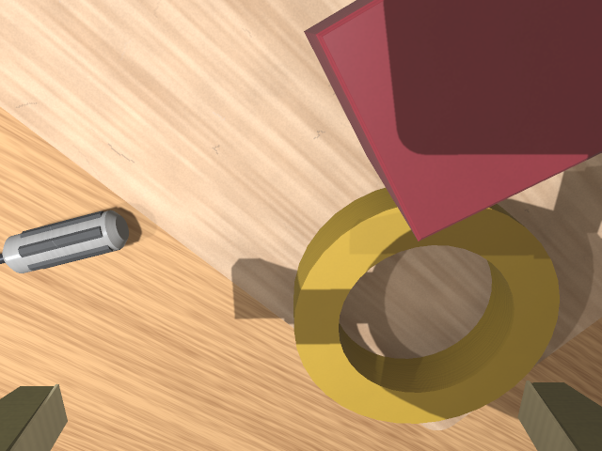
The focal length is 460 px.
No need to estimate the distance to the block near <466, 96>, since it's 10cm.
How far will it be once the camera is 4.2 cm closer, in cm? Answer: Going by the figure you gave, it's 5.8 cm.
